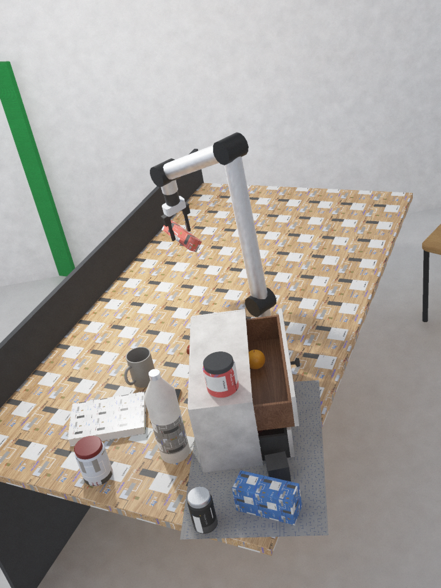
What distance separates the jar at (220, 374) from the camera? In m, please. 1.81 meters
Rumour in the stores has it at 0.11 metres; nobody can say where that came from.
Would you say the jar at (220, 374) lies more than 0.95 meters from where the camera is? Yes
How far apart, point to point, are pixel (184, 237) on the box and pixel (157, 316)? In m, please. 0.37 meters
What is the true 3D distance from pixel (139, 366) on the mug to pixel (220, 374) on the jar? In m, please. 0.53 meters
